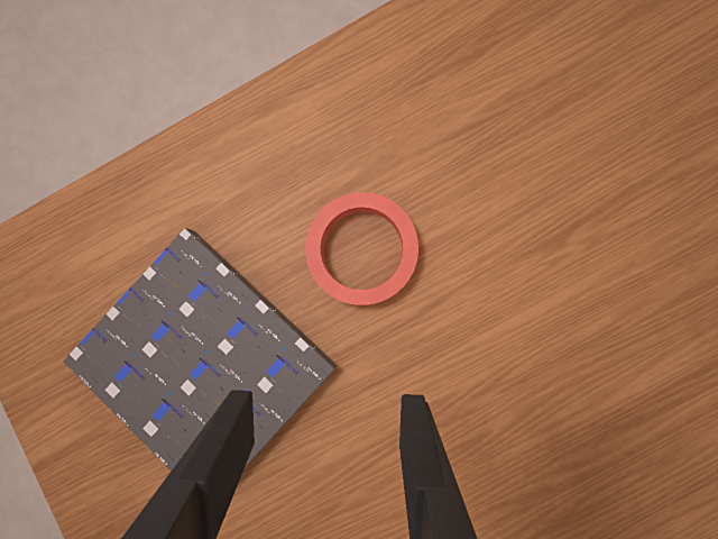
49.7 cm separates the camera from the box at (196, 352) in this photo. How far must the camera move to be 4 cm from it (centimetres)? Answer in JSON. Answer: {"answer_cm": 45.7}
